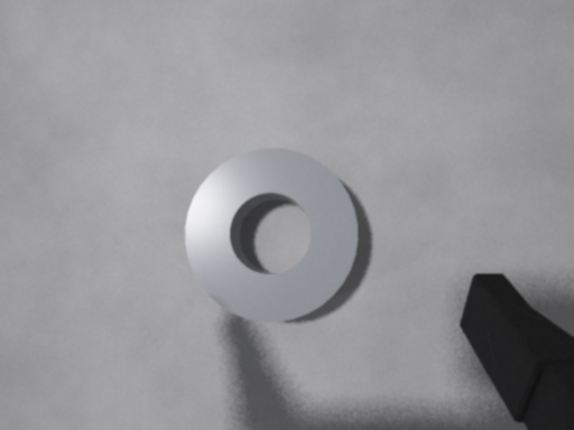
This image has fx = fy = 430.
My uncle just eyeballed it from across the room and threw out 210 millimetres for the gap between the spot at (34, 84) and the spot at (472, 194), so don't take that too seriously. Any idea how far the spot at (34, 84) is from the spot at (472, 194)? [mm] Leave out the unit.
208
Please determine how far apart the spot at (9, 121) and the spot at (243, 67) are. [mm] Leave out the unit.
115
